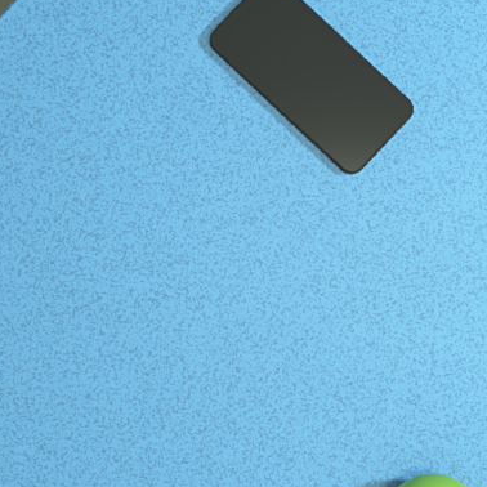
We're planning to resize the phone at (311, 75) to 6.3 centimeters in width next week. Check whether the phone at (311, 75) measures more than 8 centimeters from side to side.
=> no
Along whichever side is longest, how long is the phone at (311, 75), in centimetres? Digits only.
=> 14.1
